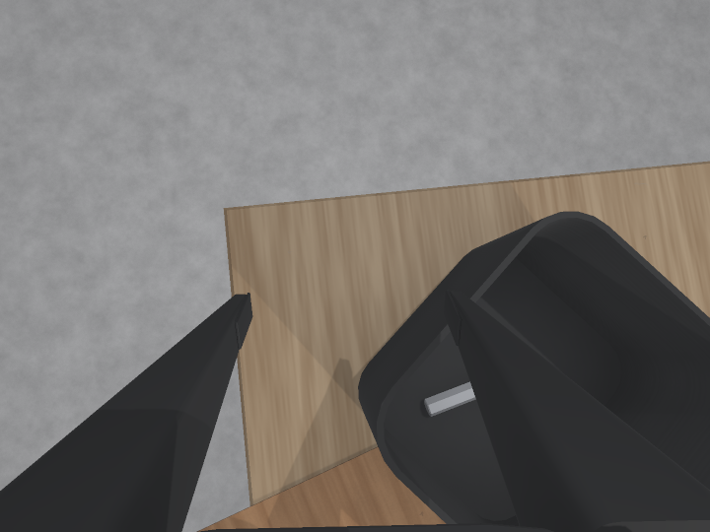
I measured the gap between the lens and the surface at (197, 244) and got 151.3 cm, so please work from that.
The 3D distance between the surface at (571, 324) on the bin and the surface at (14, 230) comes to 173 cm.
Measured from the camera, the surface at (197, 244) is 151.3 cm away.
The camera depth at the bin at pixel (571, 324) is 31.9 cm.
